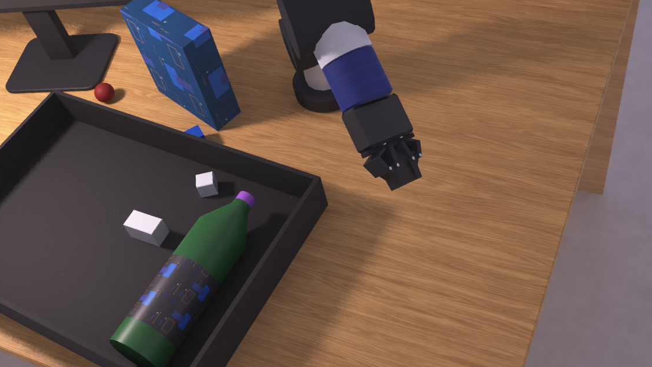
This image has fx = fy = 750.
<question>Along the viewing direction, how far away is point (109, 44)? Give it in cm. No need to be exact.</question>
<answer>161 cm, roughly.</answer>
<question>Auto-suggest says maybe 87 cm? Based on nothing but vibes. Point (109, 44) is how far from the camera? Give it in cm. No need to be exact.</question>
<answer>Roughly 161 cm from the viewpoint.</answer>
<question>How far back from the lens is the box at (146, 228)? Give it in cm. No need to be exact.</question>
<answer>I'd estimate 124 cm.</answer>
